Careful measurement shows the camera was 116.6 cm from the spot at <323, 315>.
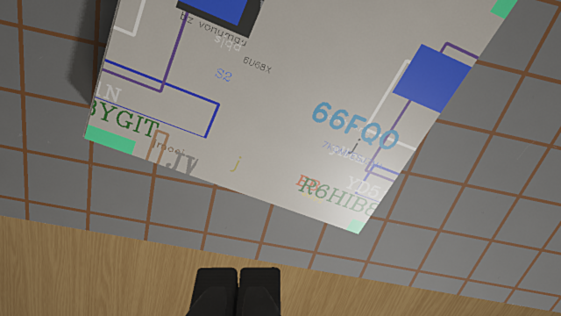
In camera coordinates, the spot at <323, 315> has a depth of 116.6 cm.
